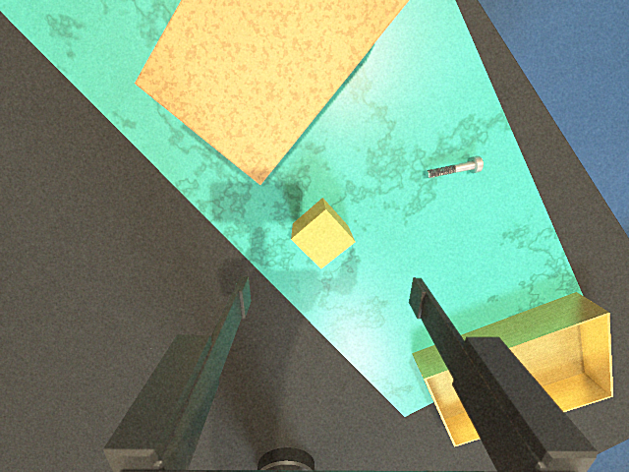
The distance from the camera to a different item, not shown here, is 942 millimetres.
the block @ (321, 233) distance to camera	231 millimetres
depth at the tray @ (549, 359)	353 millimetres
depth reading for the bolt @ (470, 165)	243 millimetres
